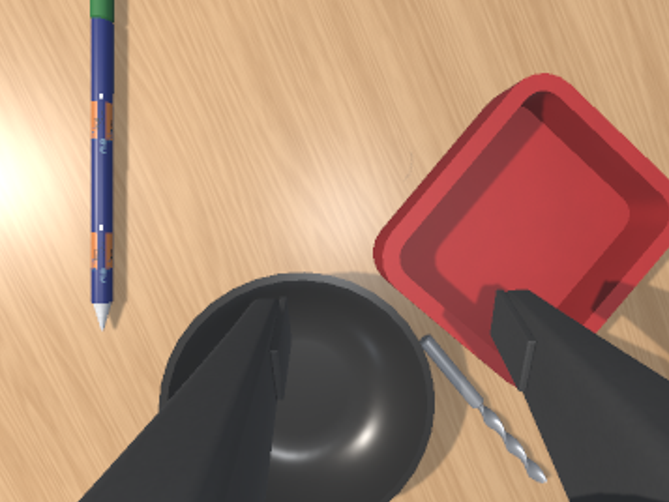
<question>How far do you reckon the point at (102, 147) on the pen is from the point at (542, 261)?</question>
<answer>about 18.6 centimeters</answer>
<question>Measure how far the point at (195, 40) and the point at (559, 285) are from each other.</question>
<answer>about 18.4 centimeters</answer>
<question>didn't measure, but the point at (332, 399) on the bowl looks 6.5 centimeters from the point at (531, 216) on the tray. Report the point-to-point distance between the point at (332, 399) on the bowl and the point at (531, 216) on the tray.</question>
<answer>about 11.6 centimeters</answer>
